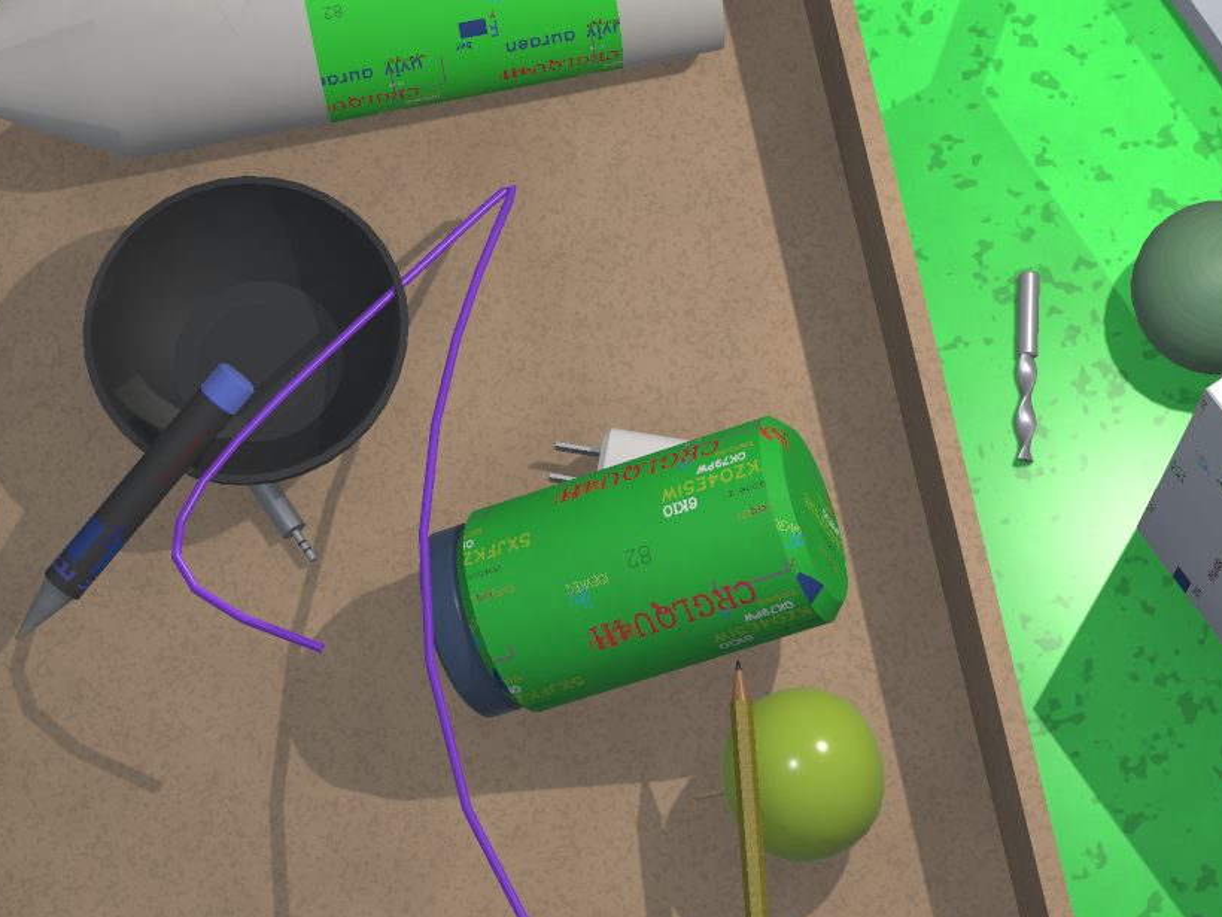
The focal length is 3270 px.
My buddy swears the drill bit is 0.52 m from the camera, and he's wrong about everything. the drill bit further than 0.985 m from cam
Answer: Yes
